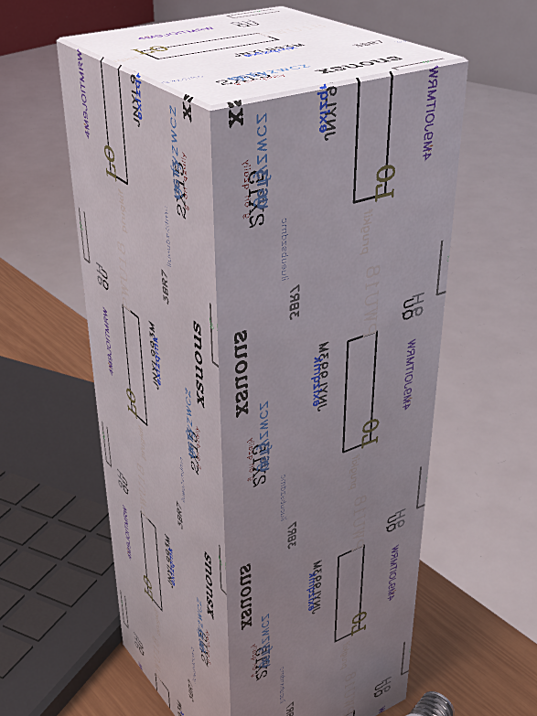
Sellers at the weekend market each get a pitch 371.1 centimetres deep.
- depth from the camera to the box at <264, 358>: 23.6 centimetres
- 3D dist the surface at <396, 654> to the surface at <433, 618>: 5.3 centimetres
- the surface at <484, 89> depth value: 355 centimetres
